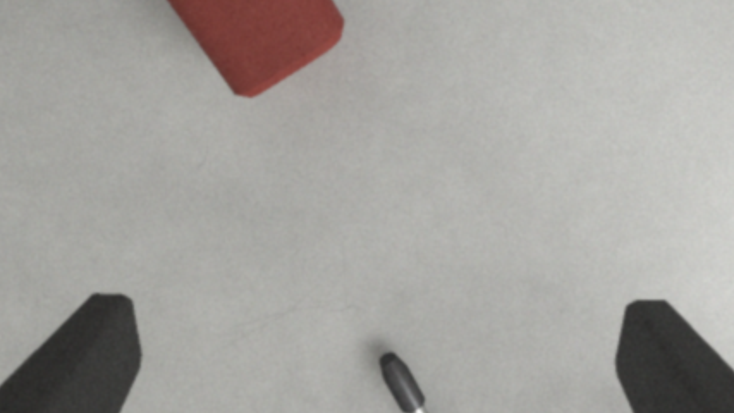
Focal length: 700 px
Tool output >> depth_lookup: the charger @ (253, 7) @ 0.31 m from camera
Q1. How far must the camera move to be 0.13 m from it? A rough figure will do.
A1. 0.18 m

